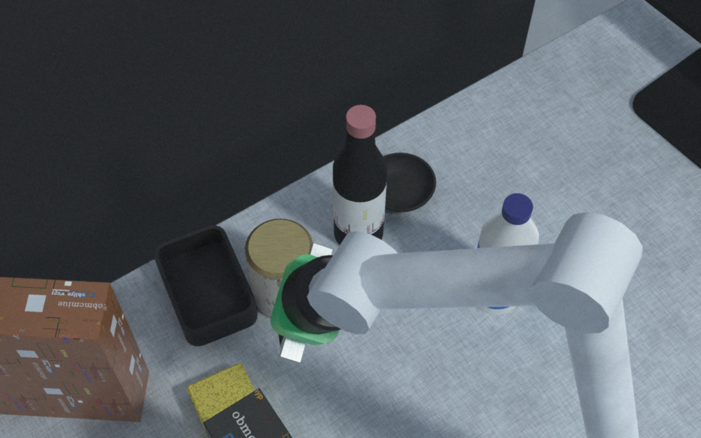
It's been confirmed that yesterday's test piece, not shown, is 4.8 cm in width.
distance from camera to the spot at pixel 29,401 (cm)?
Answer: 104 cm
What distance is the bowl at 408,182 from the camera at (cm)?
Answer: 123.4 cm
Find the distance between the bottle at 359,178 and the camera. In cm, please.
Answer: 105.7 cm
